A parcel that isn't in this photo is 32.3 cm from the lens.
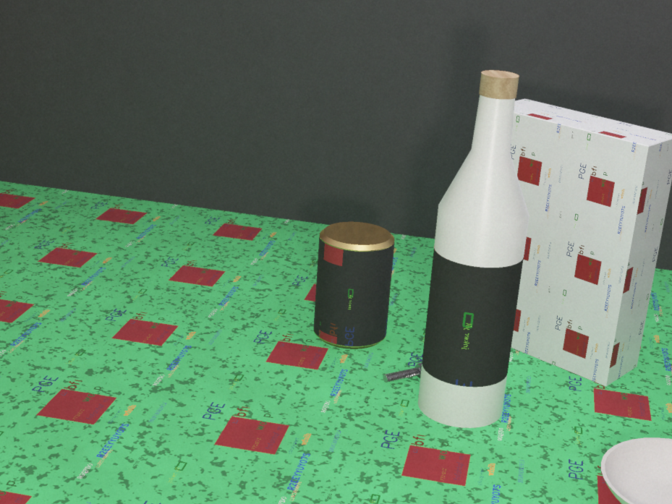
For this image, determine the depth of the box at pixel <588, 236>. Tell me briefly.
Approximately 96.5 cm.
